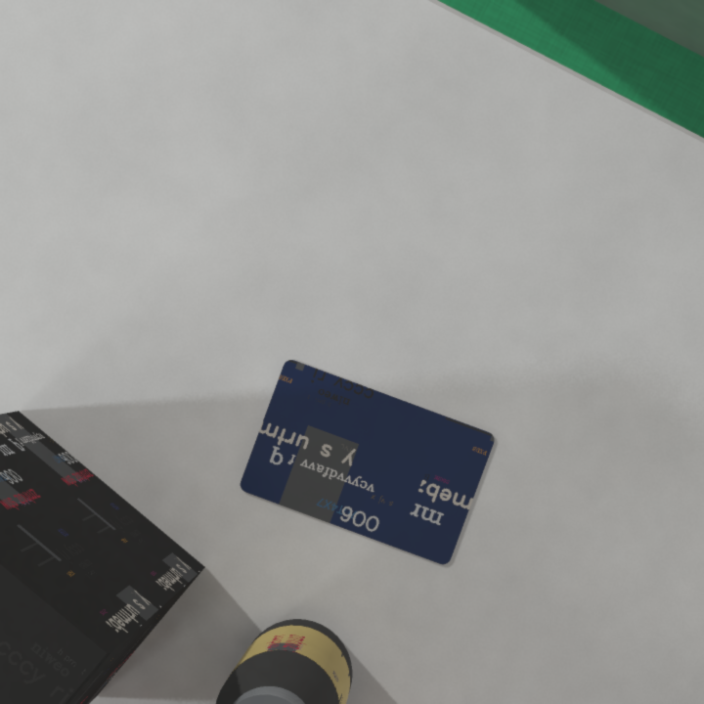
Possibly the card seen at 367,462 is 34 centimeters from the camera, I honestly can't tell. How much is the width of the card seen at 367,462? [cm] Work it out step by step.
Depth ≈ 65.9 cm
Opposite edges: (343, 527), (391, 396)
Span in pixels = √((391 - 343)² + (527 - 396)²) = 140 px
Focal length ≈ 1720 px
Actual span = depth · span in pixels / focal length = 65.9 · 140 / 1720 = 5.4 cm
